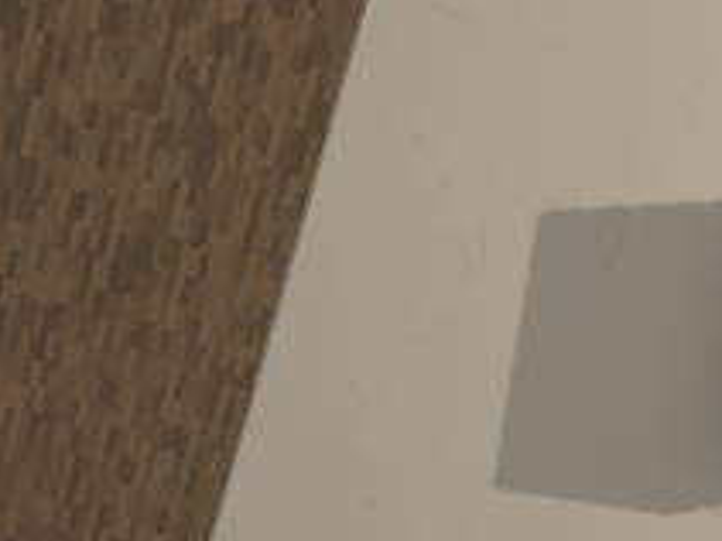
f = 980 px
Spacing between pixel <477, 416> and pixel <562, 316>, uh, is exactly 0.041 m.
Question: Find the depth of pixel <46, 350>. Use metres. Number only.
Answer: 0.885

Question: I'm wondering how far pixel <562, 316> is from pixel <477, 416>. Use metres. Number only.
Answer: 0.041

